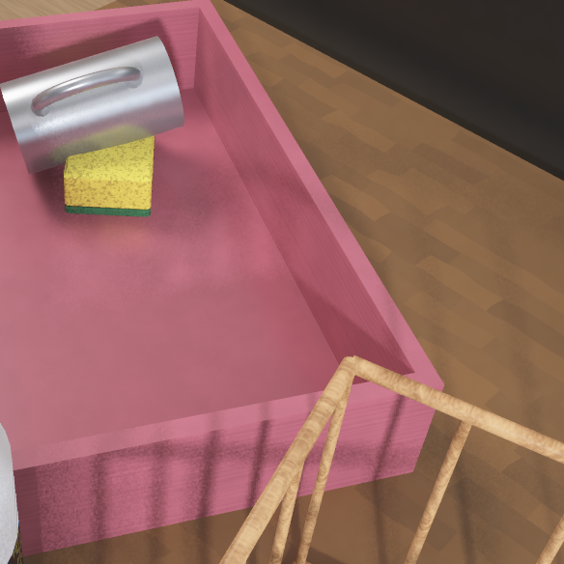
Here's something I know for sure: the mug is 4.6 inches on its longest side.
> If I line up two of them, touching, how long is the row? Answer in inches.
9.2 inches
